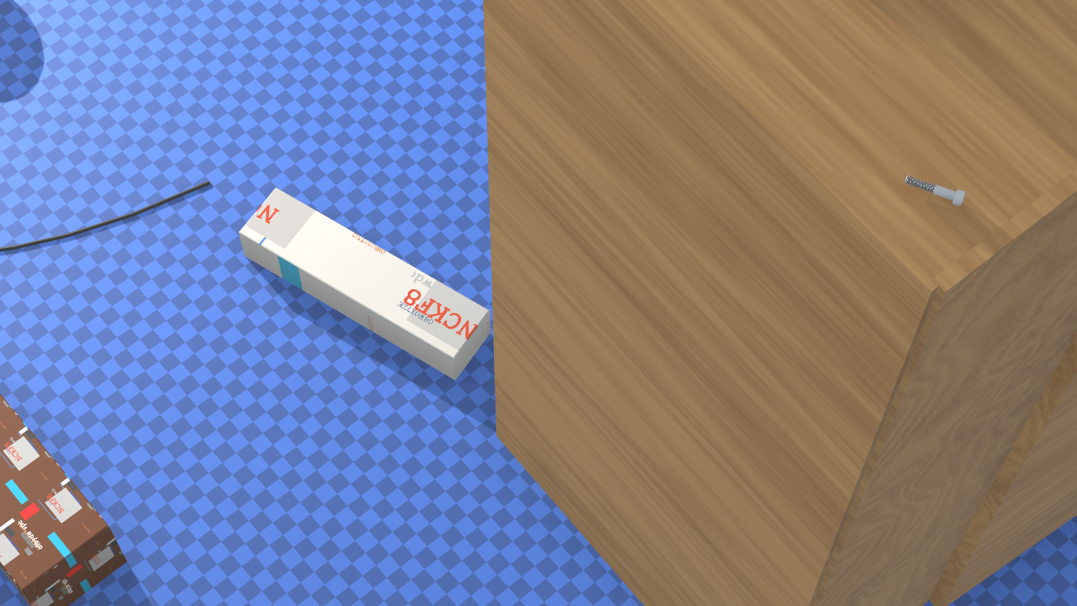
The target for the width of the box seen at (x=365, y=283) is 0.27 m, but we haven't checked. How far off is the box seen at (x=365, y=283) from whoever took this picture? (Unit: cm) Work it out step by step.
Actual size ≈ 5.5 cm
Endpoints: (345, 314), (383, 250)
Size in pixels = √((383 − 345)² + (314 − 250)²) = 74 px
Focal length ≈ 1940 px
Distance = focal length × actual size / size in pixels = 1940 × 5.5 / 74 = 144.2 cm
